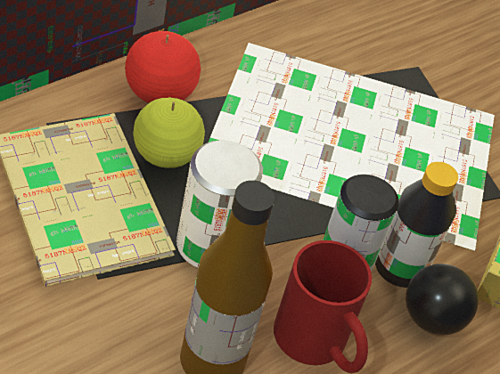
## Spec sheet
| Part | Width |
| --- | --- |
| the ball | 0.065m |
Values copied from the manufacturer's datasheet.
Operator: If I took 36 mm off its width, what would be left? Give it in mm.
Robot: 29
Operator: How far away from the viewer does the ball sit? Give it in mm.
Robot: 969
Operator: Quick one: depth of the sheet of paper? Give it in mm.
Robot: 1179
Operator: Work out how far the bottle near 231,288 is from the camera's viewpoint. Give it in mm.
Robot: 837
